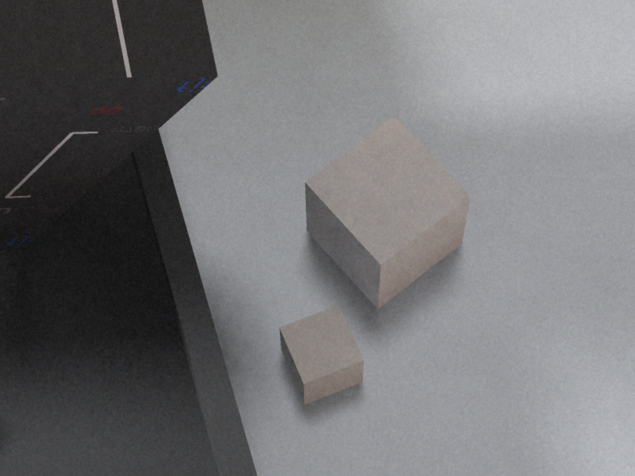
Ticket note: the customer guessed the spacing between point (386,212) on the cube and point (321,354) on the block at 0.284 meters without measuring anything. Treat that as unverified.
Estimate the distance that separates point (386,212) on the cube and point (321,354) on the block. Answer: About 0.062 meters
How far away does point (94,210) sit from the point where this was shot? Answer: About 0.734 meters
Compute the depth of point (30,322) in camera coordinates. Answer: About 0.713 meters
